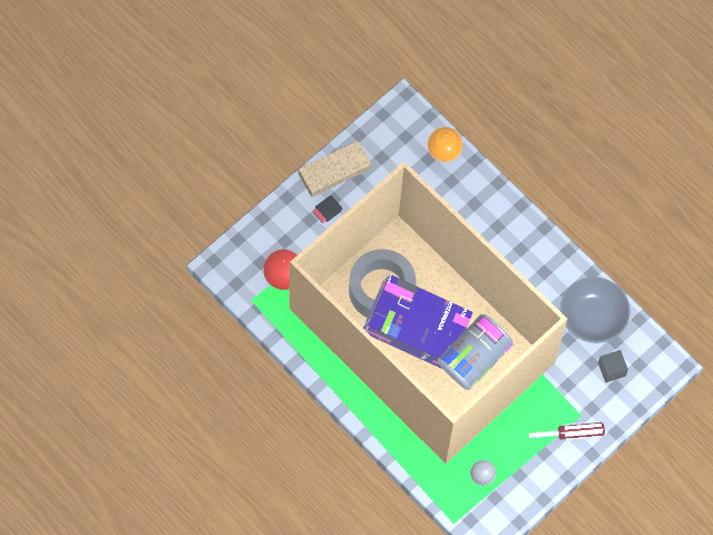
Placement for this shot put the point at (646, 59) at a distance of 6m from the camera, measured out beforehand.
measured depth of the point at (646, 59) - 6m.
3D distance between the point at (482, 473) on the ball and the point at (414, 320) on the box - 0.28m.
